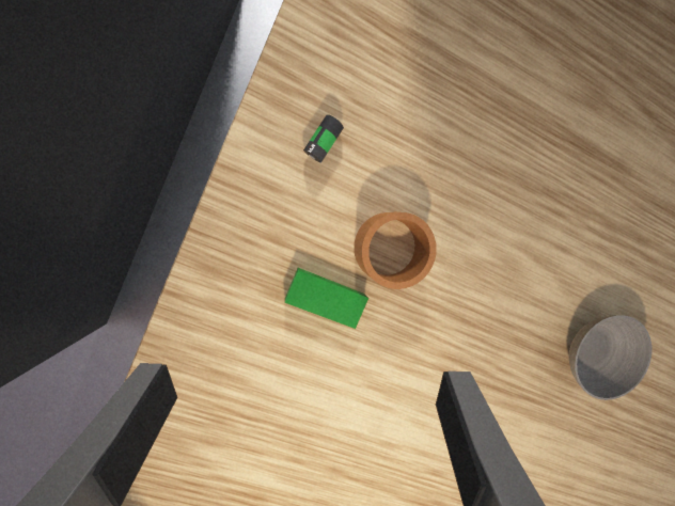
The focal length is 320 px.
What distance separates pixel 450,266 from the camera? About 0.444 meters
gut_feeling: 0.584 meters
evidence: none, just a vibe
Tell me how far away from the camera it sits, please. About 0.444 meters
